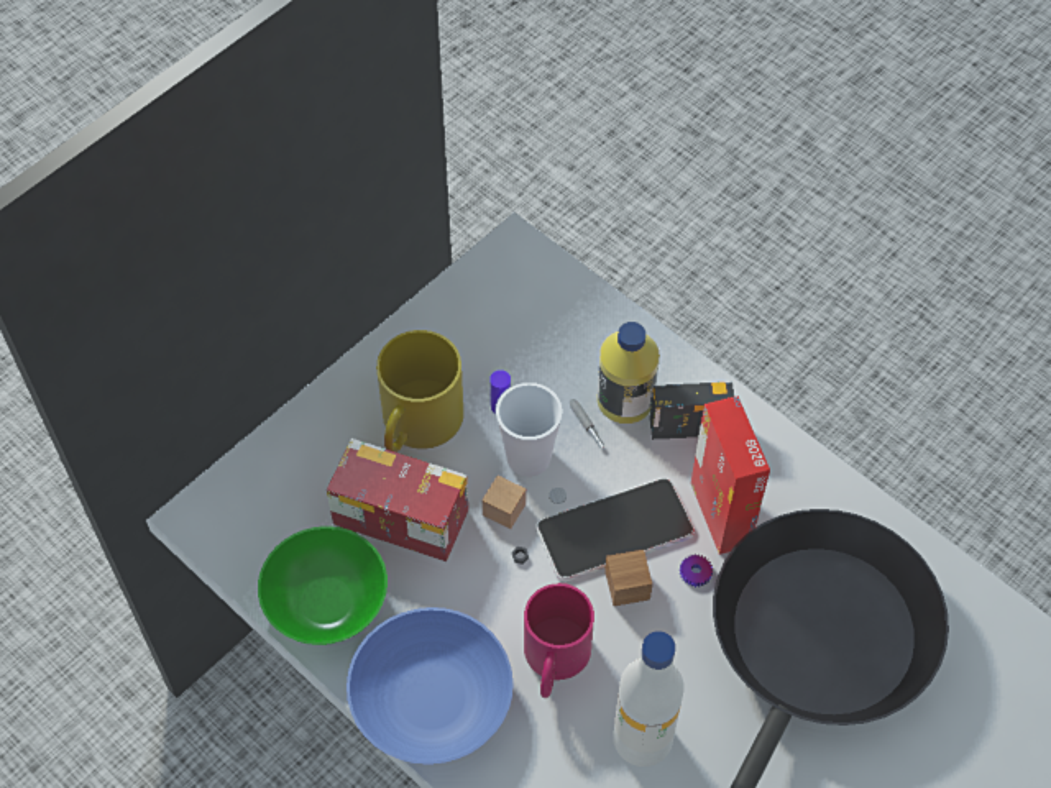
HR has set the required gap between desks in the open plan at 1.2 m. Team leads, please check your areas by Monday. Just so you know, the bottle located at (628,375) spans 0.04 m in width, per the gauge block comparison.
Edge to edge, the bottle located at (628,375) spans 0.04 m.
